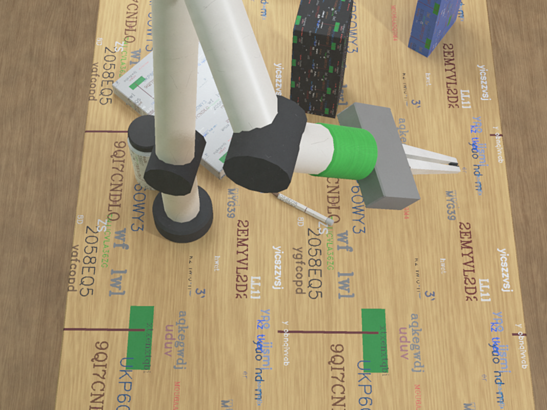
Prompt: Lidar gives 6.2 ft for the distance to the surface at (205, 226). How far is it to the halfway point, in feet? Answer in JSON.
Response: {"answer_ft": 3.1}

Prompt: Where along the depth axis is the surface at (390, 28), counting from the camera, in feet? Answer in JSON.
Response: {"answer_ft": 7.1}

